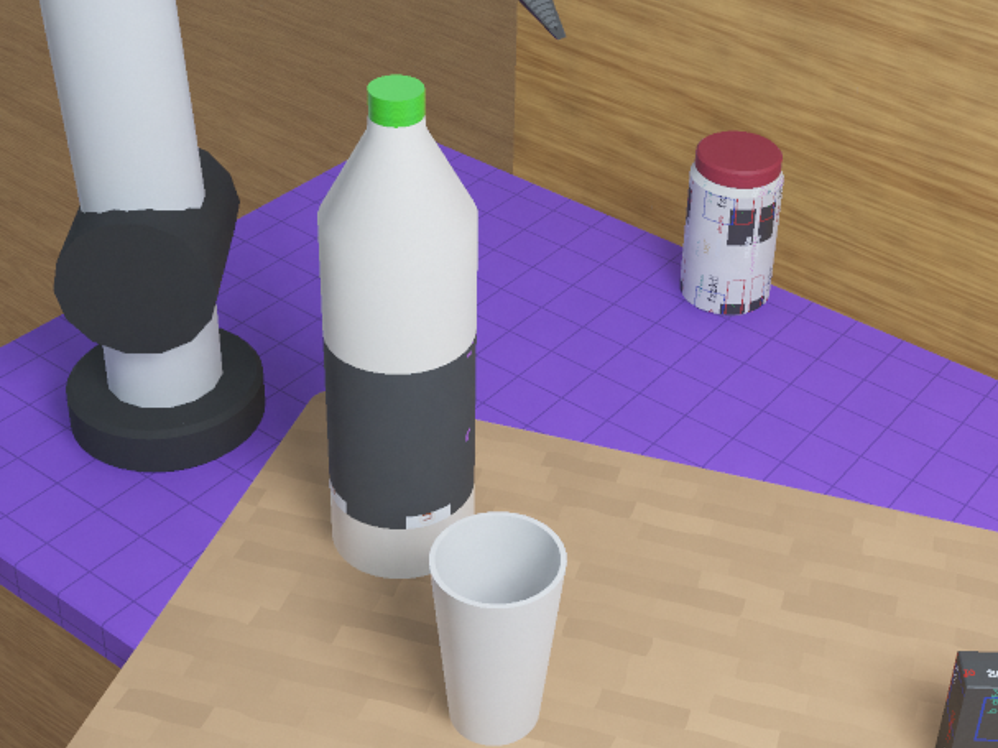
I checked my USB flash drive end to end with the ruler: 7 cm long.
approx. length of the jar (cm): 14
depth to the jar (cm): 120
